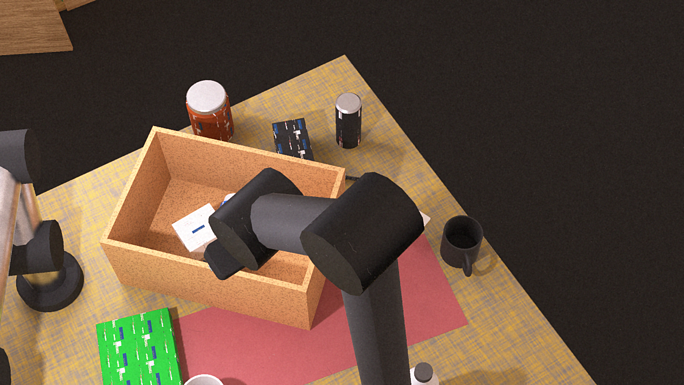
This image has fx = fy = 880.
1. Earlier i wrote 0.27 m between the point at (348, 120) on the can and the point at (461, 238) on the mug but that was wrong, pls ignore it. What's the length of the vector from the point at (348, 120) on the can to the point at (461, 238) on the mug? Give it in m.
0.33 m
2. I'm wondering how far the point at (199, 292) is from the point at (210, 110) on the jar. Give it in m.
0.37 m
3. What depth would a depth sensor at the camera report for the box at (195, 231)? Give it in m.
1.63 m
